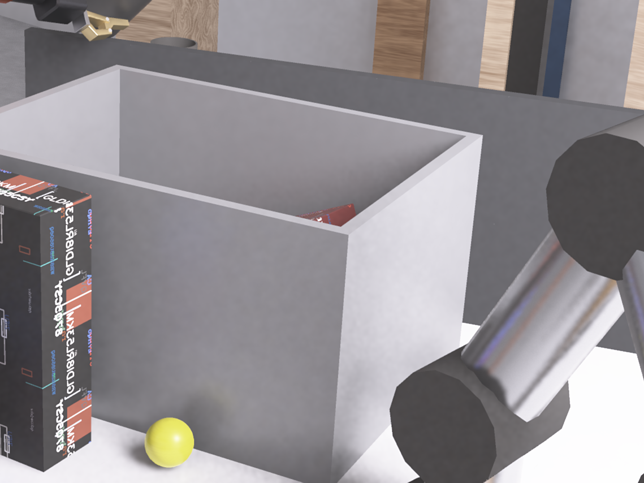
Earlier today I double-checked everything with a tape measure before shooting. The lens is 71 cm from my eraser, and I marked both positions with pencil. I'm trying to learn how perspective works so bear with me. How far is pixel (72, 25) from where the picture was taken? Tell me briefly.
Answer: It's about 553.4 cm away.
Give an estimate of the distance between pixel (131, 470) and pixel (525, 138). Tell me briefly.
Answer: 76.8 cm or so.
